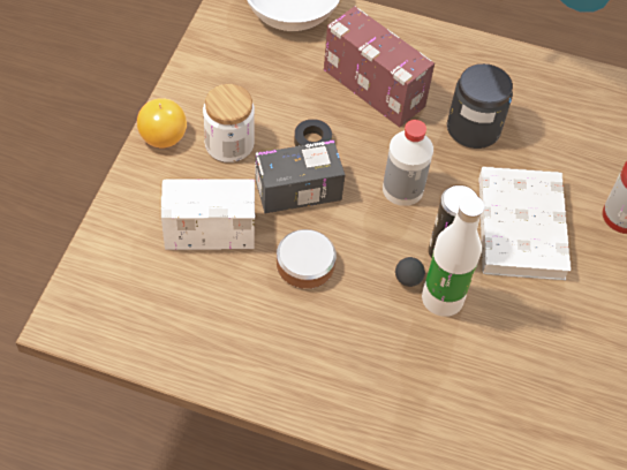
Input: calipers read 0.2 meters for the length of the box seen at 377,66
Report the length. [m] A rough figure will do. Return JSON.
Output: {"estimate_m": 0.2}
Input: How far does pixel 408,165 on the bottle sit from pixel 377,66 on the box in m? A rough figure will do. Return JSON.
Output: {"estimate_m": 0.2}
